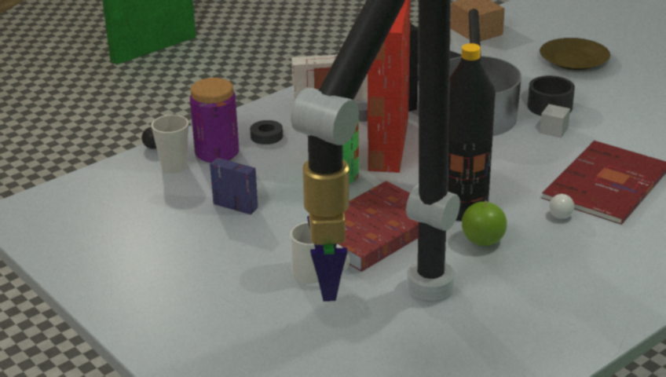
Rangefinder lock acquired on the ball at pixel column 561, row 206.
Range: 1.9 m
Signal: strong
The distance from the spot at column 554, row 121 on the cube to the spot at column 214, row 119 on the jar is 0.62 m.
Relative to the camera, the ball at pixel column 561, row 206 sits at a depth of 1.9 m.
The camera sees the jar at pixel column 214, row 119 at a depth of 2.04 m.
